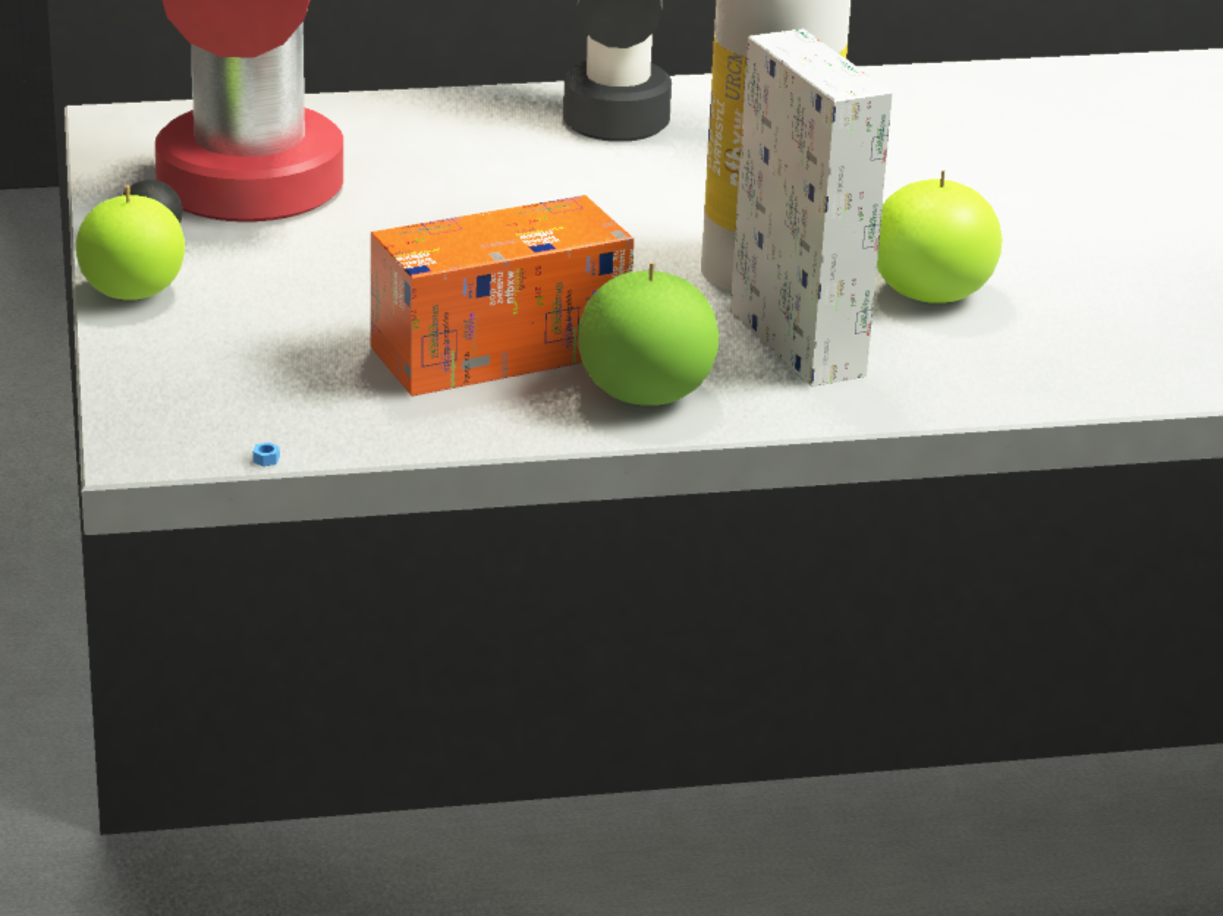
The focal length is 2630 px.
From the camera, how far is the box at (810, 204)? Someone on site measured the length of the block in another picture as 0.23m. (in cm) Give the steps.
Real size: about 18.4 cm
Endpoints: (800, 375), (821, 43)
Apparent size = sqrt((821 - 800)^2 + (375 - 43)^2) = 333 px
Distance from the camera = focal length * real size / apparent size = 2630 * 18.4 / 333 = 145.3 cm
